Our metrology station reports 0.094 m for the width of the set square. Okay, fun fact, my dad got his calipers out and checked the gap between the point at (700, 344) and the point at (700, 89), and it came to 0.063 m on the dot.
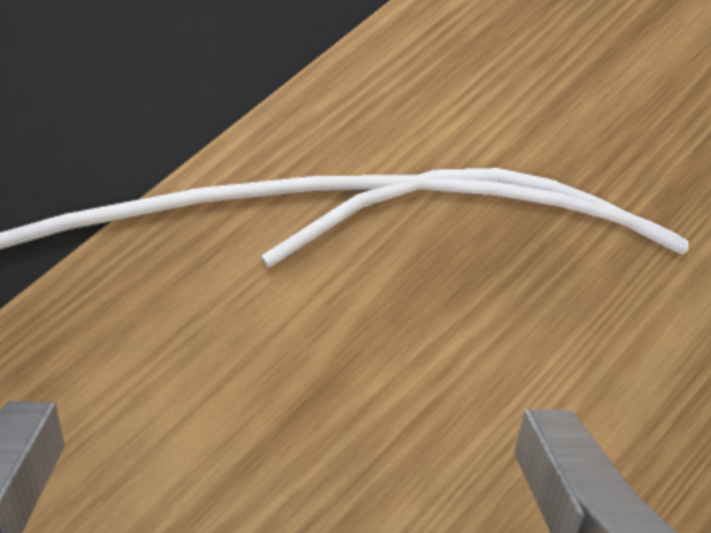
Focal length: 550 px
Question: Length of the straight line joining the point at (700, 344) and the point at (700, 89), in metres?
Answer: 0.063

